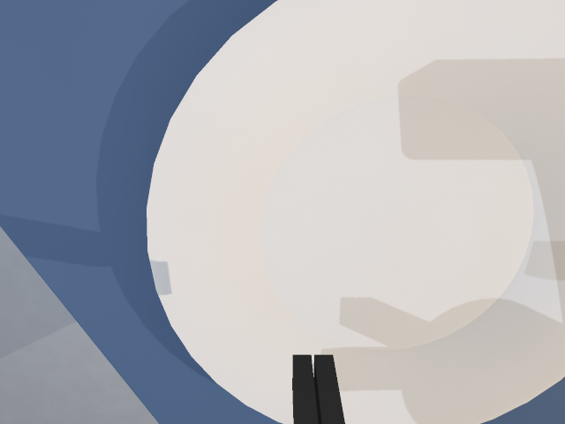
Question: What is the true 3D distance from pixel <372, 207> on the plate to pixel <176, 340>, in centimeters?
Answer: around 11.6 cm

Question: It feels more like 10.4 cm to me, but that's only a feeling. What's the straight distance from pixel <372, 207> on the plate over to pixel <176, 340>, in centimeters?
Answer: around 11.6 cm

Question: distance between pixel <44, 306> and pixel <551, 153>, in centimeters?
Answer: around 141.9 cm

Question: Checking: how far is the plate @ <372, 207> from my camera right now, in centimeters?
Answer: around 17.4 cm

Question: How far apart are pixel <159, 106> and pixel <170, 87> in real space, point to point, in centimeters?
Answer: around 0.9 cm

